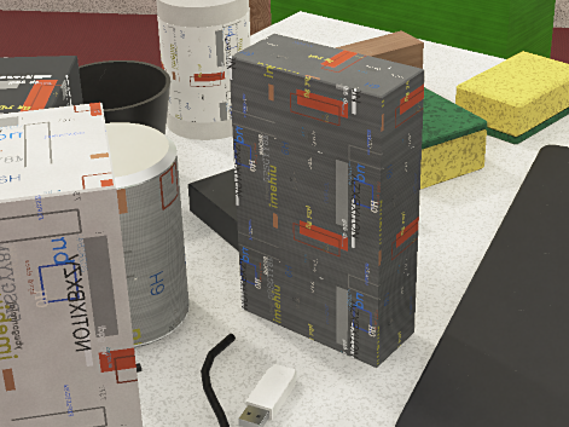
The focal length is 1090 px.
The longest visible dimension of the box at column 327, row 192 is 16.5 centimetres.
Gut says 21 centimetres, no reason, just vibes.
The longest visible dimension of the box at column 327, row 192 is 16.5 centimetres.
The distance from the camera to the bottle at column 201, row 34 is 79.8 centimetres.
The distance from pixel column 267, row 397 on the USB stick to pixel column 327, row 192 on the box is 10.9 centimetres.
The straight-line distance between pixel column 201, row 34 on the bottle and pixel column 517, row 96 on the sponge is 23.5 centimetres.
